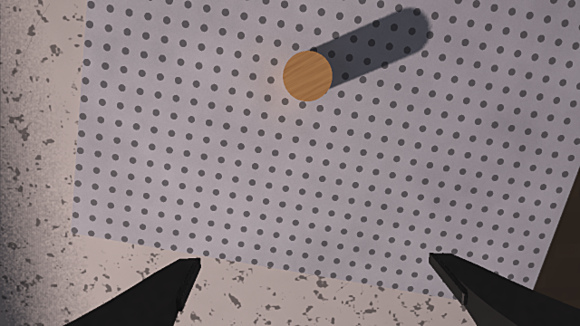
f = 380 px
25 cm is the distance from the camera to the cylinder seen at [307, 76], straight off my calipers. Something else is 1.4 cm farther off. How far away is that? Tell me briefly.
That would be 26.4 cm.
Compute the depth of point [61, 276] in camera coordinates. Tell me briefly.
The camera is 32.4 cm from point [61, 276].
